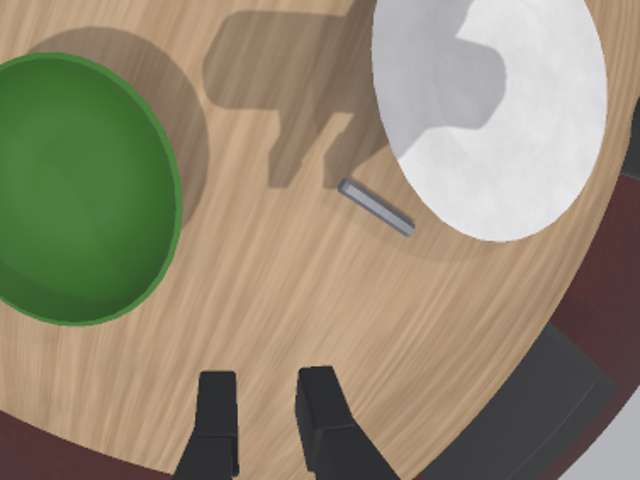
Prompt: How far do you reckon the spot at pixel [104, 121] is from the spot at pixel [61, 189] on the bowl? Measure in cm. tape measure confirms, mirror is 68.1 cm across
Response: around 4.8 cm

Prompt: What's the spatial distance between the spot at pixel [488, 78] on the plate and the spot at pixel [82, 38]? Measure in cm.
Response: around 23.6 cm

